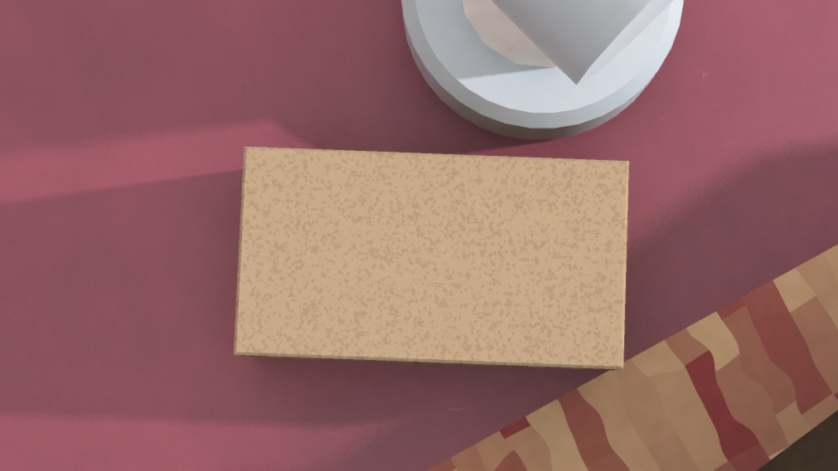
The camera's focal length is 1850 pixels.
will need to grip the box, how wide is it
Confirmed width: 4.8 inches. 4.8 inches
